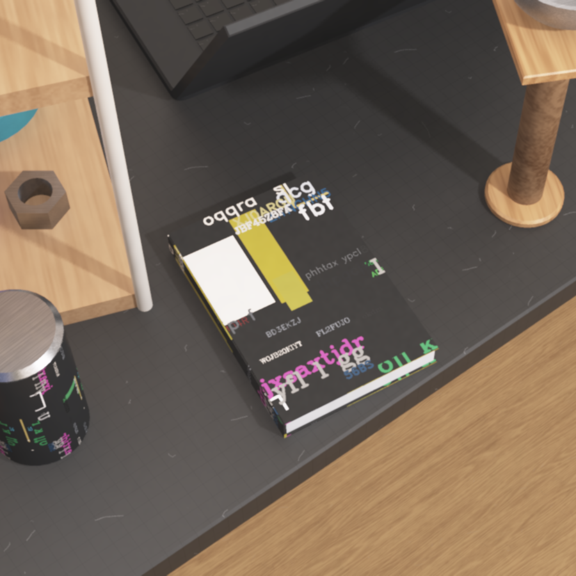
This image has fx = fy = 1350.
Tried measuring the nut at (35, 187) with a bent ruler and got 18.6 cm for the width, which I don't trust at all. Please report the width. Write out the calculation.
Distance ~ 97.5 cm
Edges: (12, 214), (62, 185)
Size in pixels = sqrt((62 - 12)**2 + (214 - 185)**2) = 58 px
True size = distance * size in pixels / focal length = 97.5 * 58 / 1350 = 4.2 cm
